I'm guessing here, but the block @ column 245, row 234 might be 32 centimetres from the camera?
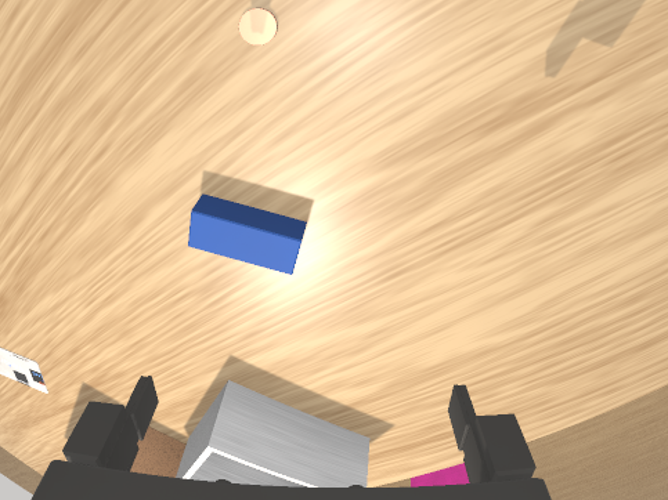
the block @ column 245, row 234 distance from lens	23.7 centimetres
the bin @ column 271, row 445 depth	32 centimetres
